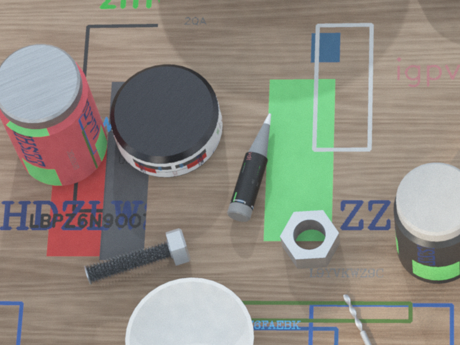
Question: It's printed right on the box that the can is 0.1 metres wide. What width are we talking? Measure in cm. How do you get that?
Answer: Actual size: about 10.0 cm (as stated)
So the width is 10.0 cm.
